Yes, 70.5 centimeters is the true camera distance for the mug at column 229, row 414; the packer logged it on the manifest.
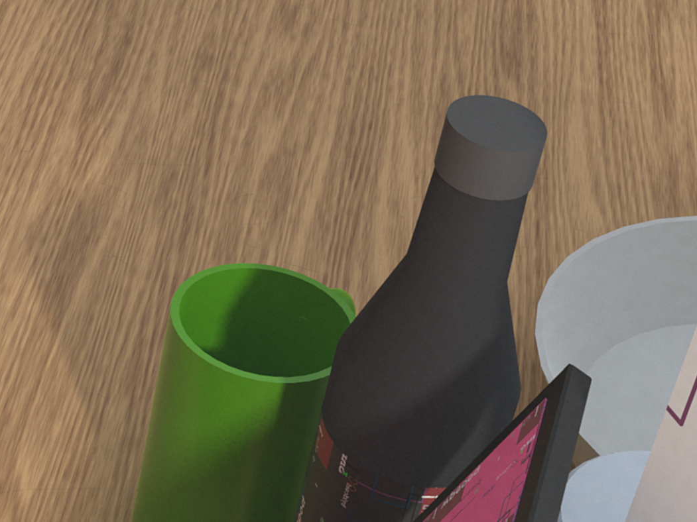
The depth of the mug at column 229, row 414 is 70.5 centimeters.
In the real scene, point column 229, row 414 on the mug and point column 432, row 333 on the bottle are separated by 10.8 centimeters, point to point.
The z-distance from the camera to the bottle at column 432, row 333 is 62.4 centimeters.
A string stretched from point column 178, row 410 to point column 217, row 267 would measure 5.7 centimeters.
